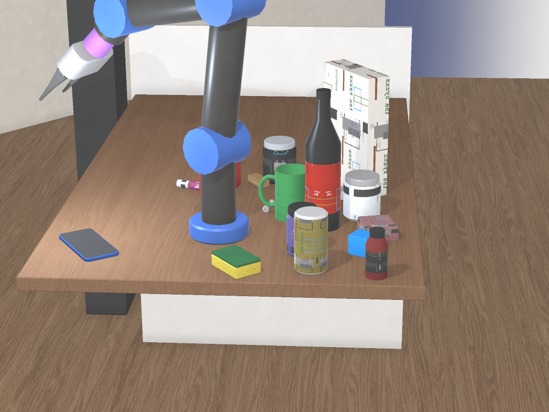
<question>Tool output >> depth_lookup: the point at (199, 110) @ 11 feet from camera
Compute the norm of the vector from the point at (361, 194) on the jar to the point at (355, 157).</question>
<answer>0.6 feet.</answer>
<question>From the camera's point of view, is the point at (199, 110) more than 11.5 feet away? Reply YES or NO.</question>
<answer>NO.</answer>
